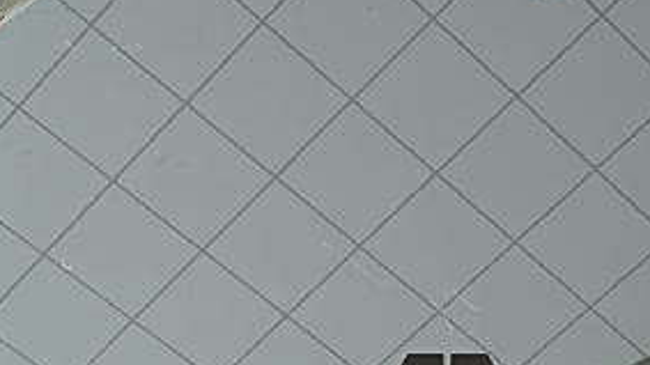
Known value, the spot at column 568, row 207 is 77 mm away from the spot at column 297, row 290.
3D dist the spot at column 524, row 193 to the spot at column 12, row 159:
133 mm.
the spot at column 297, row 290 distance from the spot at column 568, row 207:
77 mm.
